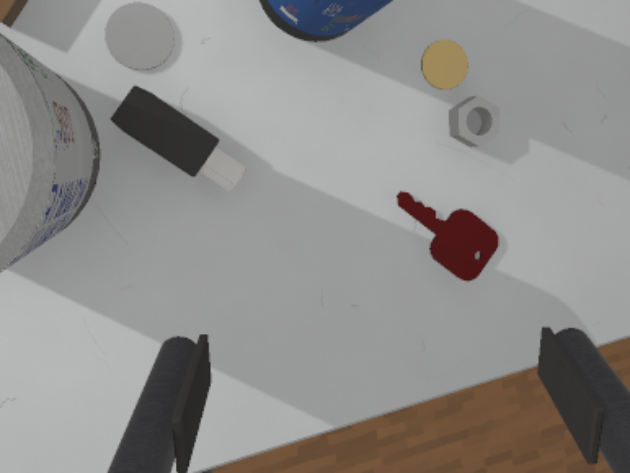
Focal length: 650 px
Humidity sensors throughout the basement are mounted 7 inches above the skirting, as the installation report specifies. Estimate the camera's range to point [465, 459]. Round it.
The camera is separated from point [465, 459] by 44 inches.
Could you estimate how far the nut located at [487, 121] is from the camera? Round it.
The camera is separated from the nut located at [487, 121] by 11 inches.
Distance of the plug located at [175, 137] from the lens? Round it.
The camera depth at the plug located at [175, 137] is 10 inches.
